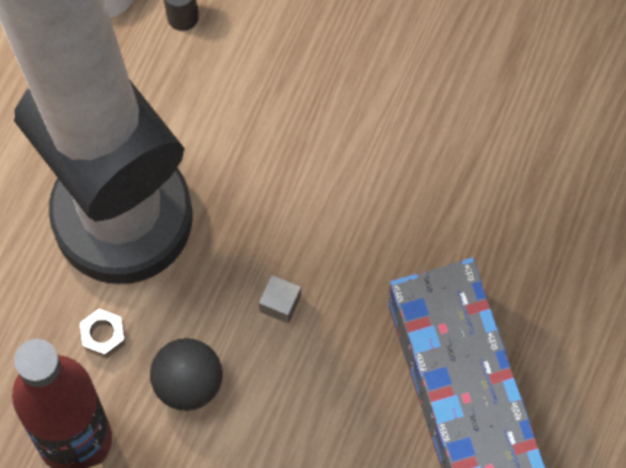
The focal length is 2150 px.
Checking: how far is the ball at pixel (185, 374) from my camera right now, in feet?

5.5 feet

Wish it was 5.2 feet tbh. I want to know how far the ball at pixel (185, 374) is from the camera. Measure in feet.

5.5 feet

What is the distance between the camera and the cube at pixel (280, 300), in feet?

5.7 feet

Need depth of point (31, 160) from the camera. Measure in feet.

5.9 feet

